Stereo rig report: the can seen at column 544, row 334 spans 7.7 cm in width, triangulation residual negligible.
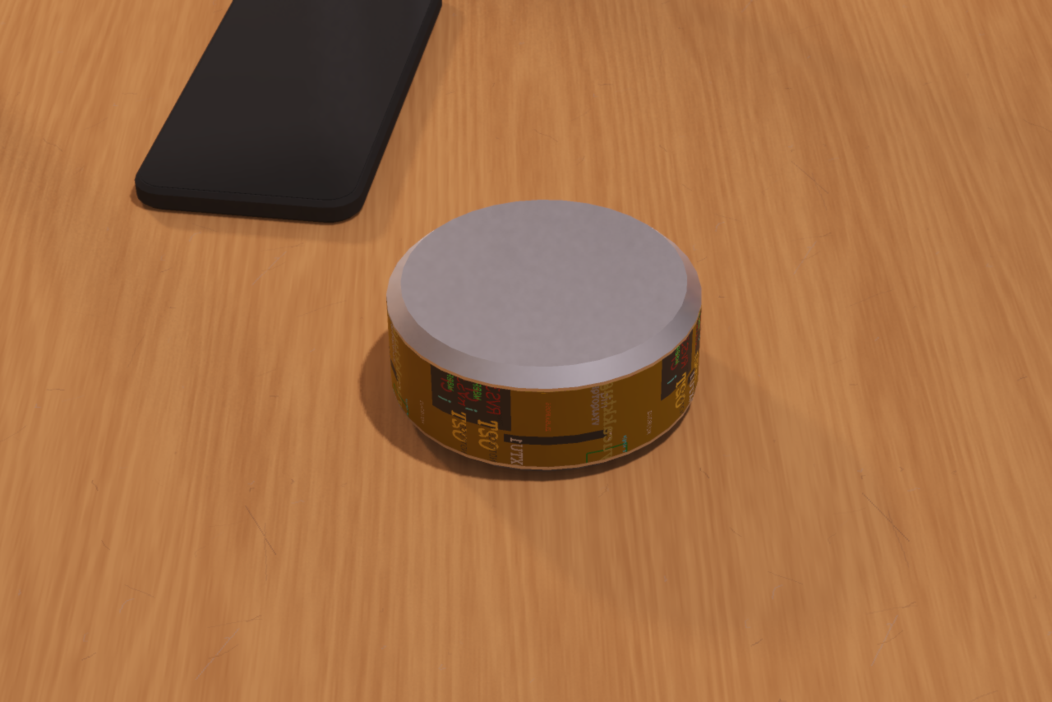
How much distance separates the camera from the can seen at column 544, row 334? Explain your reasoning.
True size ~ 7.7 cm (from the question)
Opposite edges: (389, 335), (699, 335)
Apparent size = 699 - 389 = 310 px
Focal length ~ 2160 px
Distance from the camera = focal length * true size / apparent size = 2160 * 7.7 / 310 = 53.7 cm
